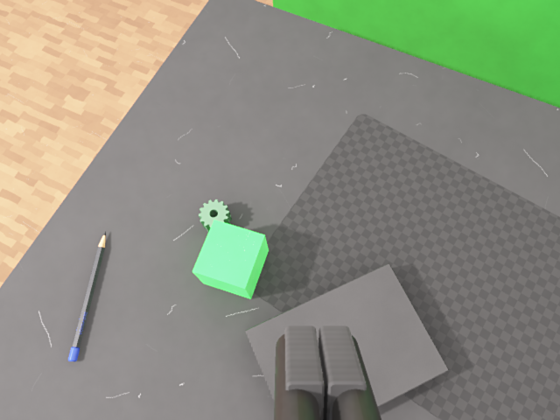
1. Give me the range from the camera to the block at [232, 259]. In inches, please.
The depth is 15.7 inches.
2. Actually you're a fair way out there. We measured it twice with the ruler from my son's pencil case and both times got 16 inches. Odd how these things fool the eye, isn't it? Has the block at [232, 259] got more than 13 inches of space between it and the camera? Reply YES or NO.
YES
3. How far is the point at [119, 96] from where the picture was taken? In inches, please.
The depth is 65.3 inches.
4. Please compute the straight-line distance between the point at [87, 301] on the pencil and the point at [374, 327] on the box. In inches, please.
10.9 inches
